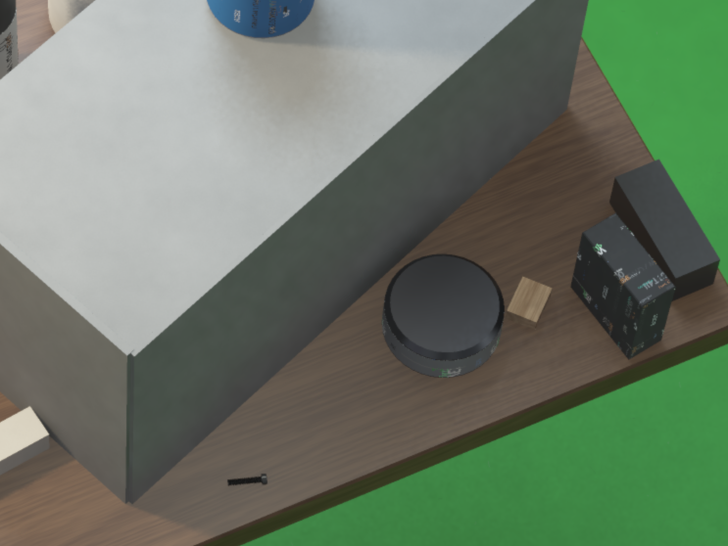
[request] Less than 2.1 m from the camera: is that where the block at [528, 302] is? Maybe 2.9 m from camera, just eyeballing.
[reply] no
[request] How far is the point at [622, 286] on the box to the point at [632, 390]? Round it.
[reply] 1 m
